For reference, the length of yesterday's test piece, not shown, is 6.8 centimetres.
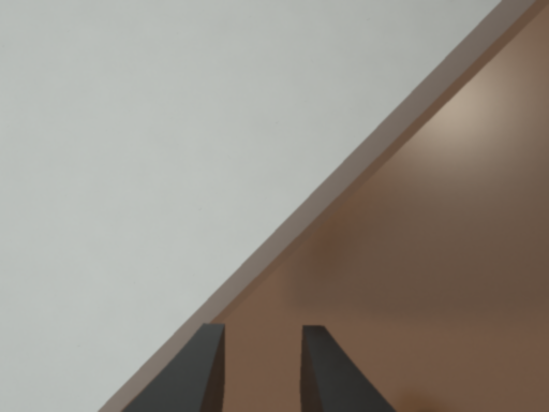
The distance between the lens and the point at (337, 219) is 13.2 centimetres.
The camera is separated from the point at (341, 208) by 13.1 centimetres.
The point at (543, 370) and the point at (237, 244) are 79.3 centimetres apart.
